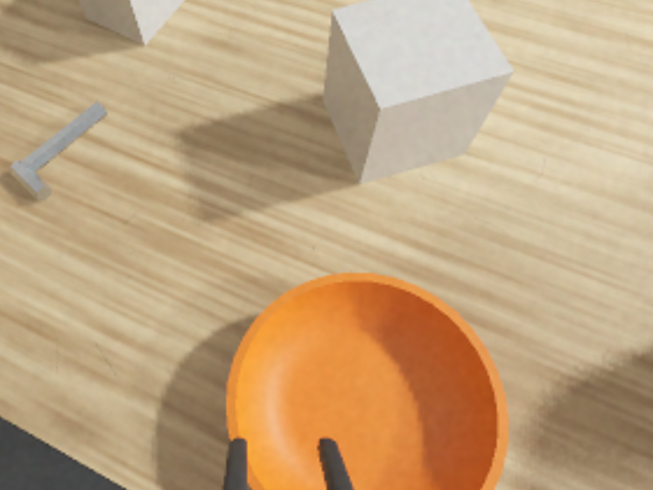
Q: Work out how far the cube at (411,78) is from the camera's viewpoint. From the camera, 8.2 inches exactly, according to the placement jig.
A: 8.2 inches, as you mentioned.
